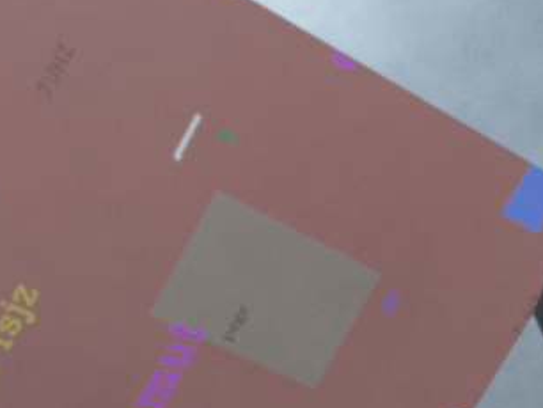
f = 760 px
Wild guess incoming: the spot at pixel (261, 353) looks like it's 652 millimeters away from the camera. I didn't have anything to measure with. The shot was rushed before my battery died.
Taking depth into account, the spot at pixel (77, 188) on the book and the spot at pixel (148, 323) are 35 millimeters apart.
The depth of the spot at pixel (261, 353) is 179 millimeters.
